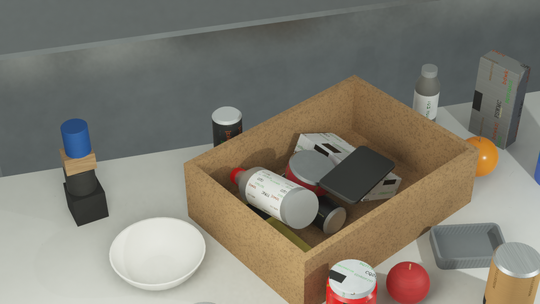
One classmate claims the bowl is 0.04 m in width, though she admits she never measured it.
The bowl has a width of 0.15 m.
